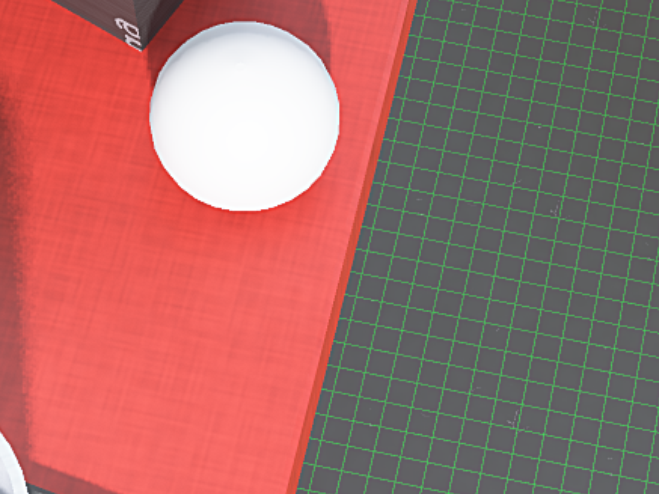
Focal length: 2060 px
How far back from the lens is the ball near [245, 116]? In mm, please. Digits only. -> 590
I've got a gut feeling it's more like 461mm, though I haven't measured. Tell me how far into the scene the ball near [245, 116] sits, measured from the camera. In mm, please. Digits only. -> 590
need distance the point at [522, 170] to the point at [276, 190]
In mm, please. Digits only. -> 1103
